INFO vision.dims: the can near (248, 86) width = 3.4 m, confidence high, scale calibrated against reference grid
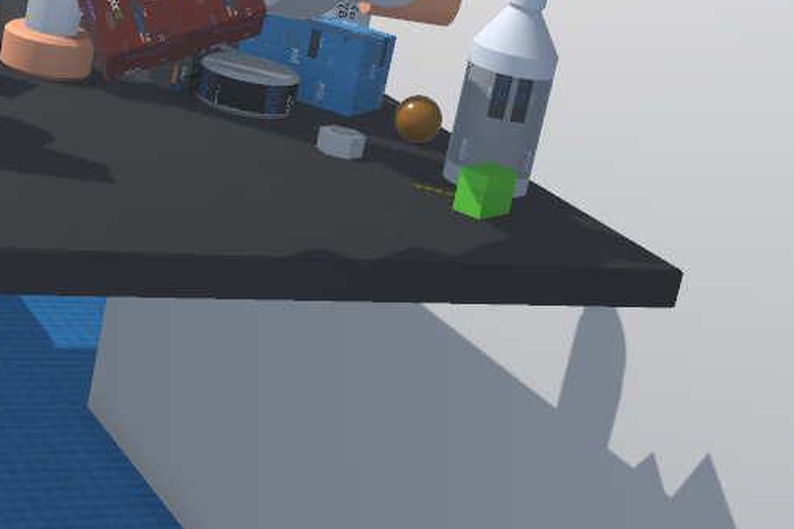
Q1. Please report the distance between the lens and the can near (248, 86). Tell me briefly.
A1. About 1.5 m from the camera.

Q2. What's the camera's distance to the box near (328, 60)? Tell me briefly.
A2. 1.58 m from the camera.

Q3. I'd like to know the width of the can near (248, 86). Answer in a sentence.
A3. It looks closer to 0.08 m, so I'd double-check that 3.4 m.

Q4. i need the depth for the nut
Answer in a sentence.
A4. The camera is 1.43 m from the nut.

